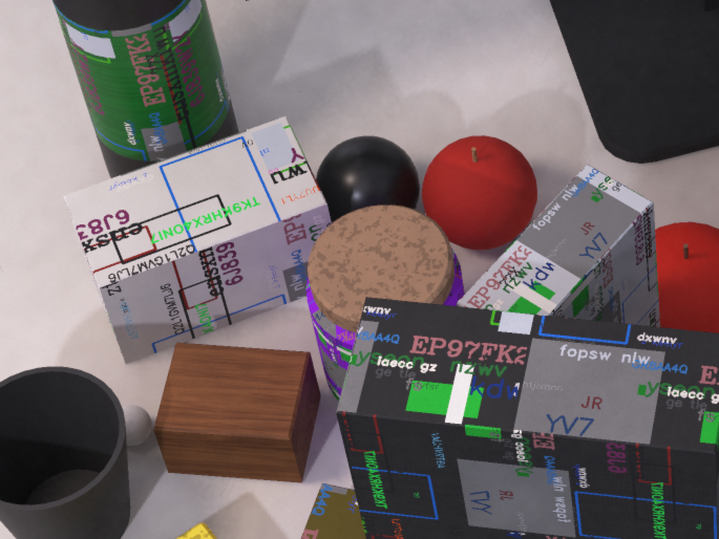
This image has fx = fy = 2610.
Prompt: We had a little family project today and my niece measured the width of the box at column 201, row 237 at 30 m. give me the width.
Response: That 30 m doesn't fit this picture. I'd estimate 0.12 m.

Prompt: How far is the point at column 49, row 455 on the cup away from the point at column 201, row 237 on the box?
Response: My estimate is 0.13 m.

